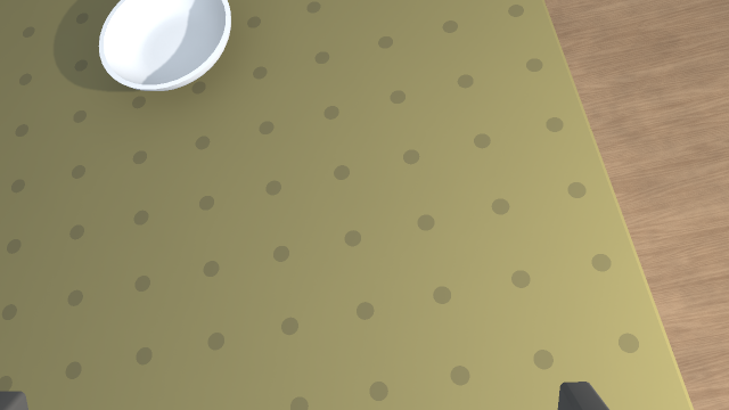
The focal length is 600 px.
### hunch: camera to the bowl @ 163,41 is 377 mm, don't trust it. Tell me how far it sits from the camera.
367 mm.

